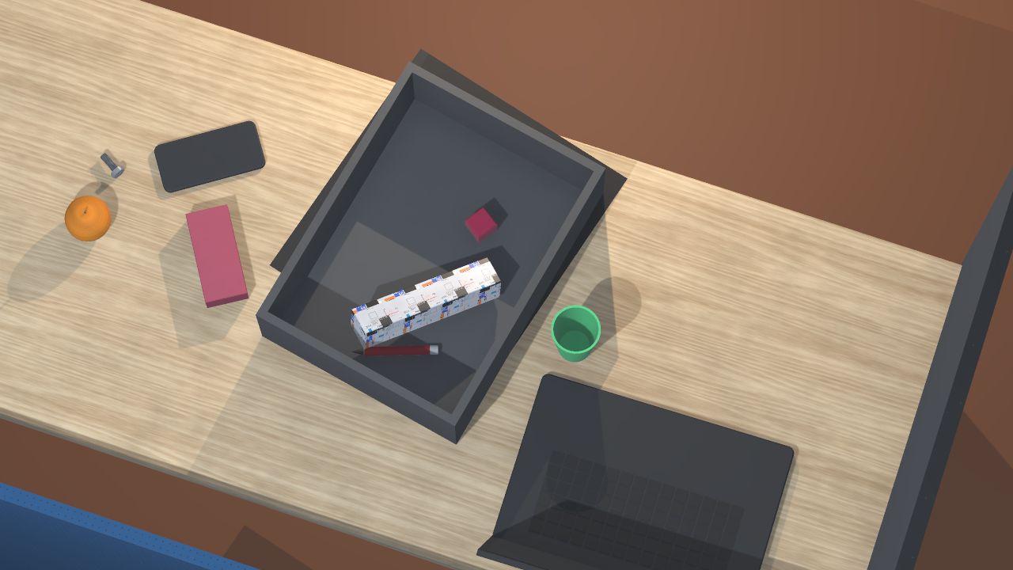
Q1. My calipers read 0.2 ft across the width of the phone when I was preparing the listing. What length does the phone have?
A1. 0.4 ft.

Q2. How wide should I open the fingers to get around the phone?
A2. 0.2 ft.

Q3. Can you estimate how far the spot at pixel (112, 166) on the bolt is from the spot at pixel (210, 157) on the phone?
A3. 0.4 ft.

